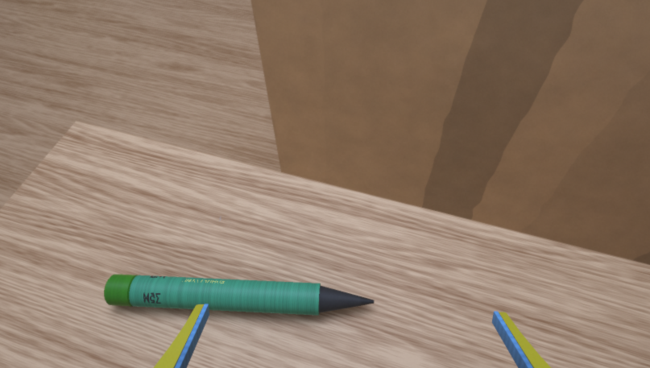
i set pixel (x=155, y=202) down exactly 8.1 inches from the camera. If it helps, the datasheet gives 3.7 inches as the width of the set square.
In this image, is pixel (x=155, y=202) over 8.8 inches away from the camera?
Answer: No.
